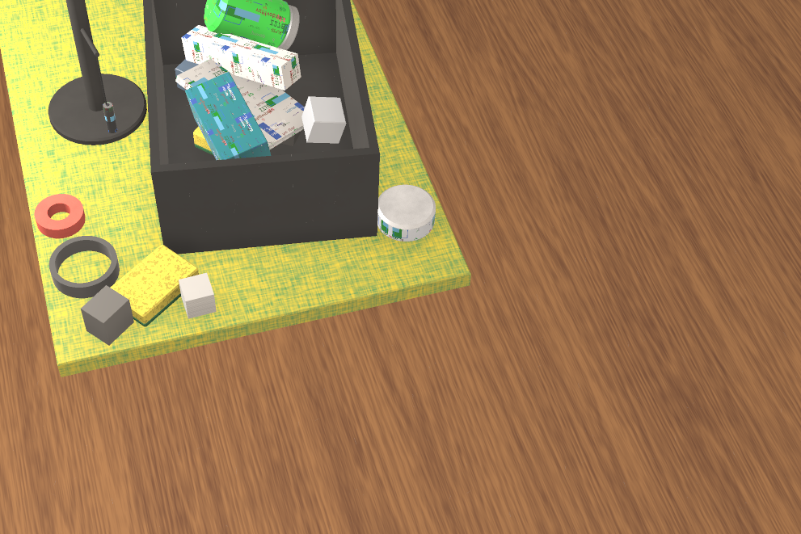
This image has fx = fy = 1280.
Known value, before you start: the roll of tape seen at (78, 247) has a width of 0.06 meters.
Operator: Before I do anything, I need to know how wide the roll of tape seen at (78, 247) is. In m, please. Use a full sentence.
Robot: For the roll of tape seen at (78, 247), the width is 0.06 meters.
